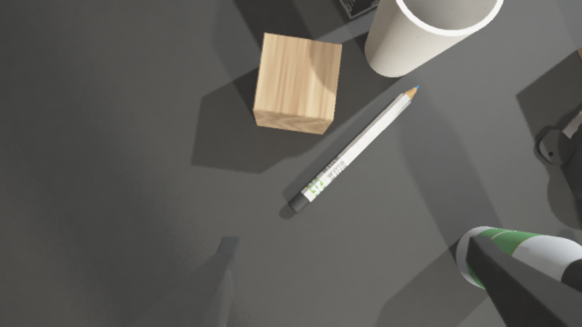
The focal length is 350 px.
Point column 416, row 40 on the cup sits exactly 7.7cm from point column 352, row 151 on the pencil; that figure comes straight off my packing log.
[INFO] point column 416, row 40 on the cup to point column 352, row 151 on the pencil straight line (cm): 7.7
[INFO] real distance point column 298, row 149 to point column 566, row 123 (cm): 18.5
